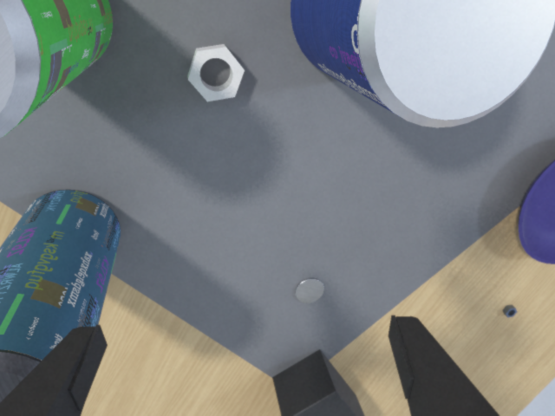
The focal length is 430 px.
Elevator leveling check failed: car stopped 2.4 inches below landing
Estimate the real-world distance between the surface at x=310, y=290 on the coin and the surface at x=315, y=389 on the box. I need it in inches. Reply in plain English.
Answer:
Around 2.9 inches.
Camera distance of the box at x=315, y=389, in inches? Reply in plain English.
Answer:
About 12.6 inches from the camera.
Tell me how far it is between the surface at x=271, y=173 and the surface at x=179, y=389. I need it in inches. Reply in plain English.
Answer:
That's roughly 7.5 inches.
